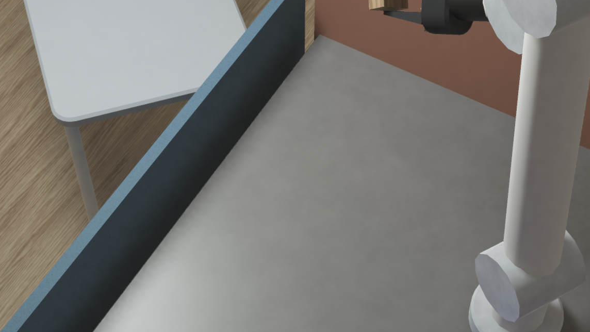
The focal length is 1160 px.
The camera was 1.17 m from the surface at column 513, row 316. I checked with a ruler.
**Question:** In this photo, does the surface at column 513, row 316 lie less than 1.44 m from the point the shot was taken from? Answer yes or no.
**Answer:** yes

